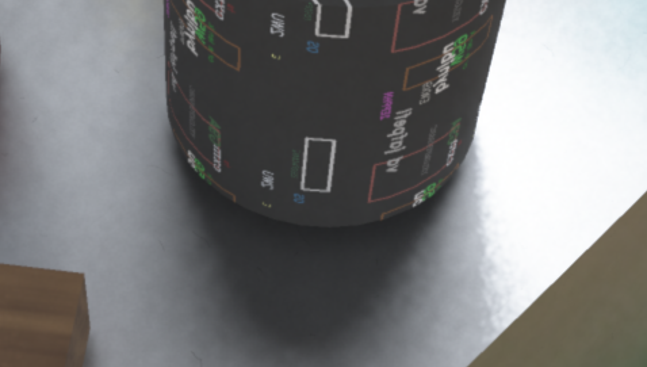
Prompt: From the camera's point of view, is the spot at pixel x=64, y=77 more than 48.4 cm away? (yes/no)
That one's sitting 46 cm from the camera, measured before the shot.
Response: no

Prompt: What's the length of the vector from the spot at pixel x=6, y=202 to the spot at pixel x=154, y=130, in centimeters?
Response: 4.7 cm

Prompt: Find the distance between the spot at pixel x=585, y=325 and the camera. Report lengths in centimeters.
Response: 50.5 cm

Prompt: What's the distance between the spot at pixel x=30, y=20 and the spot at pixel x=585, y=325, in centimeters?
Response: 19.4 cm

